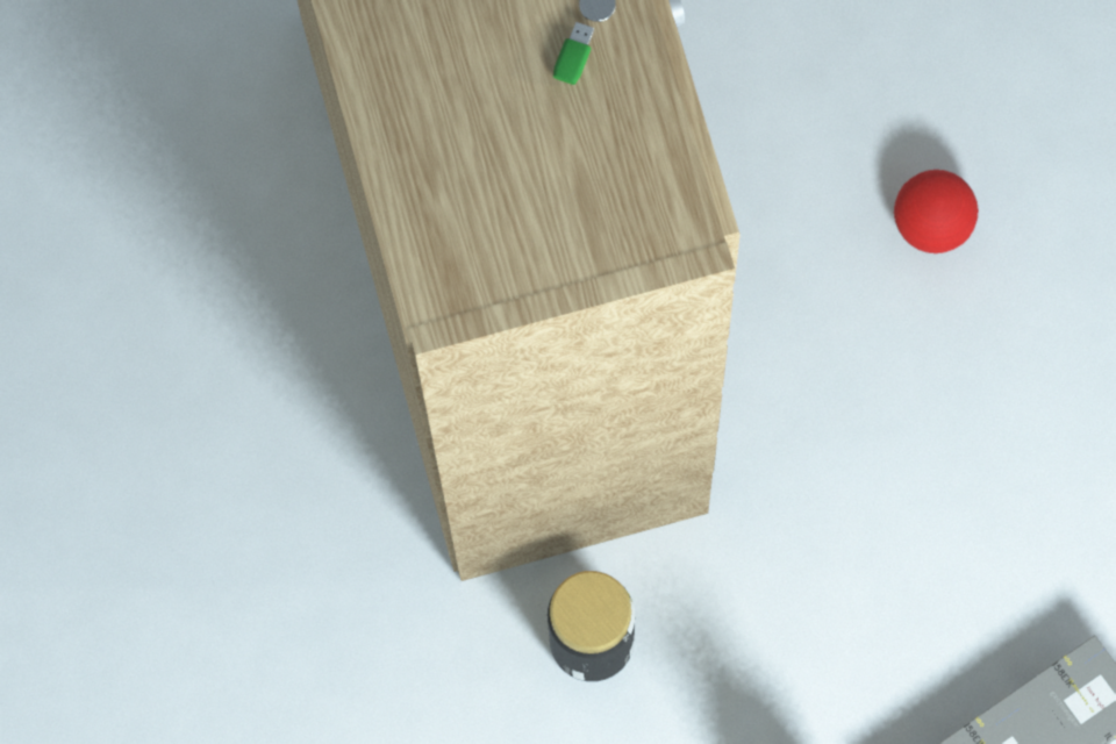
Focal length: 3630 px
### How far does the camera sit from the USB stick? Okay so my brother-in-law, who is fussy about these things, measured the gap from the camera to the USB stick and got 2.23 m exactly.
2.23 m.

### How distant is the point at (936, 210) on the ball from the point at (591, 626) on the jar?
0.44 m.

